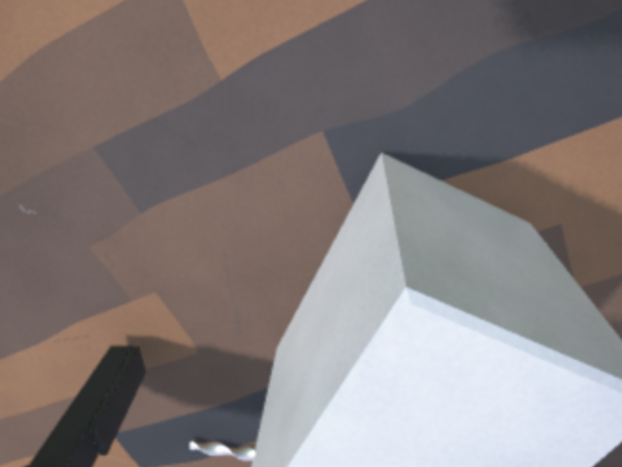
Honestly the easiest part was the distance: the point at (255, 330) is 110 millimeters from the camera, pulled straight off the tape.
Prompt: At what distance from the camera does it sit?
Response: 110 millimeters.

